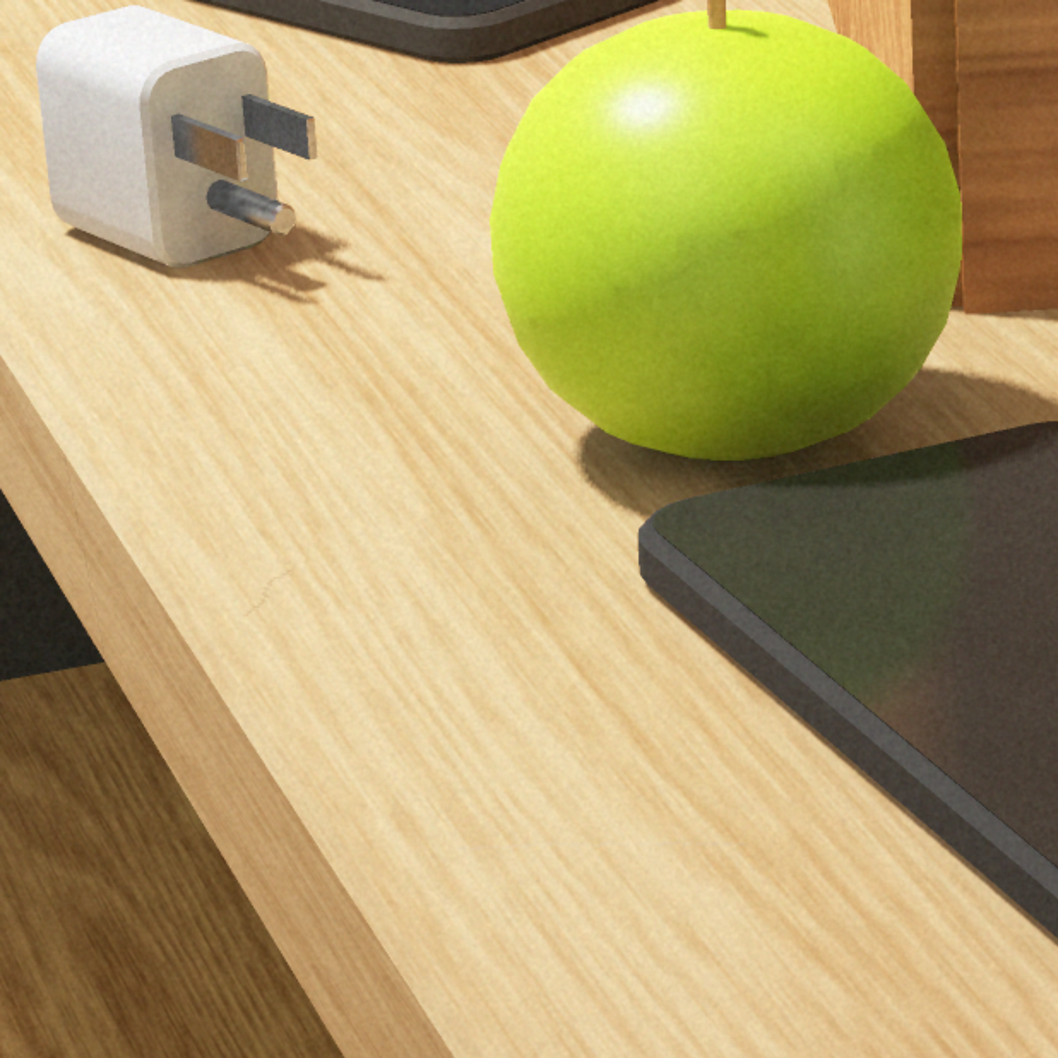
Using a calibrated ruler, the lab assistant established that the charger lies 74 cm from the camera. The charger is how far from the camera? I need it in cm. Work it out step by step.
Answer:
Depth = 74.0 cm, as given
There's nothing to calculate: the depth is 74.0 cm.
